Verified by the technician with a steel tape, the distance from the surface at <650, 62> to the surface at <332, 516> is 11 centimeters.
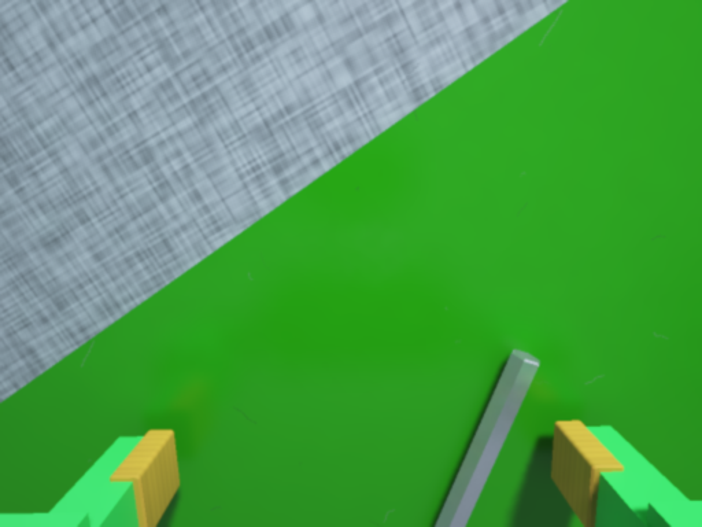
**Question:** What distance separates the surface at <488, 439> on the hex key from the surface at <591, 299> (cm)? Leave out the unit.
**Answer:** 3.4

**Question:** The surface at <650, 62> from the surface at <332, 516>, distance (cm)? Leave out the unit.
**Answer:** 11

